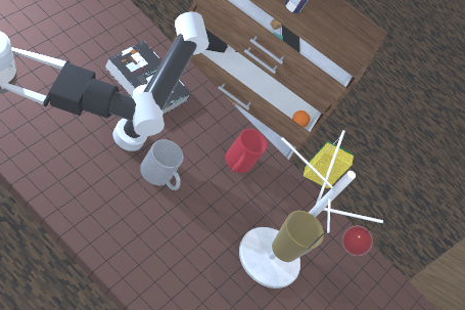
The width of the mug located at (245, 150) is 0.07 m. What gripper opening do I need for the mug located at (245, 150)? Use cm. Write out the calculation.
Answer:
Physical size ≈ 7.0 cm, as given
So the width is 7.0 cm.
